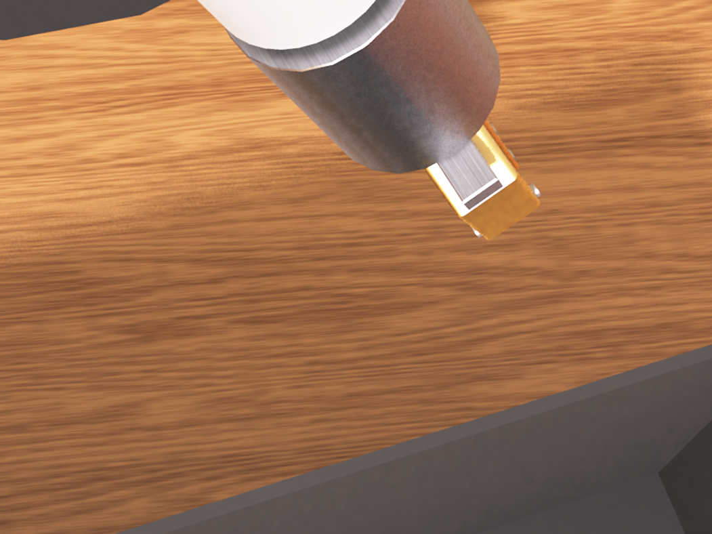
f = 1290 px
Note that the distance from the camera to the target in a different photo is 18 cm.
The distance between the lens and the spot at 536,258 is 59 cm.
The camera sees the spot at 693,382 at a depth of 41 cm.
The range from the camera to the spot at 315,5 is 28 cm.
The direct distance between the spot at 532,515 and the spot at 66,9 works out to 38 cm.
